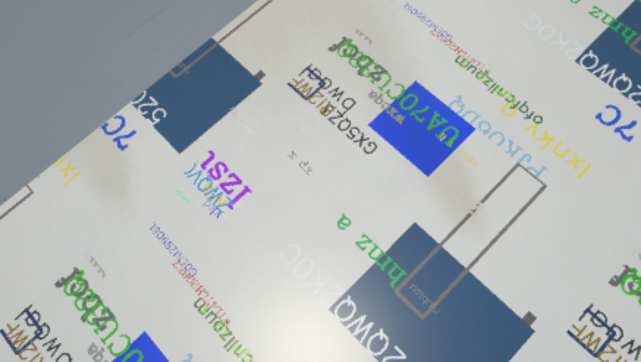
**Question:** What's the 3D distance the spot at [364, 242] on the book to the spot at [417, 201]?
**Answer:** 1.8 centimeters

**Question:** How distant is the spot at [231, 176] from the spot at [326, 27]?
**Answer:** 5.7 centimeters

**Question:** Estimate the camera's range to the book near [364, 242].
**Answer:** 15.7 centimeters

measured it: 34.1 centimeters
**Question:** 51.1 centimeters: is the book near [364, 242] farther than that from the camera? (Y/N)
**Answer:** N

